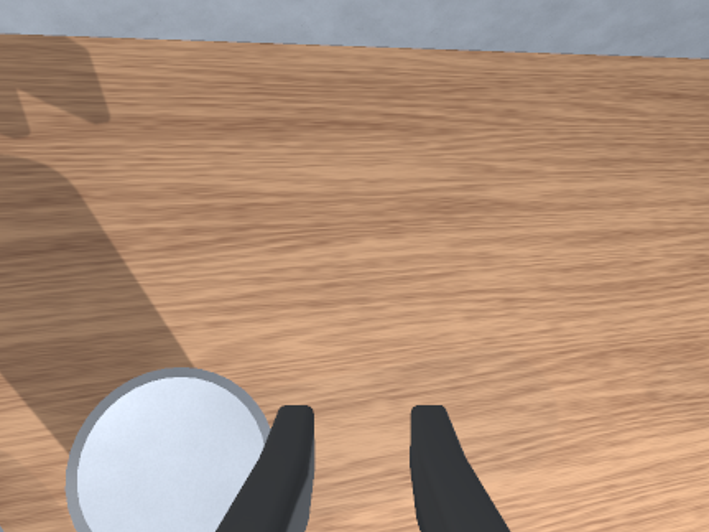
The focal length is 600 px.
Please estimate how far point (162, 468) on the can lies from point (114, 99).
It comes to 25cm.
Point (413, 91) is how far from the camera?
42cm, roughly.
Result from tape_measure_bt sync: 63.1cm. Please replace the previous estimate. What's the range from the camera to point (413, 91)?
No need to estimate: it's 63.1cm.
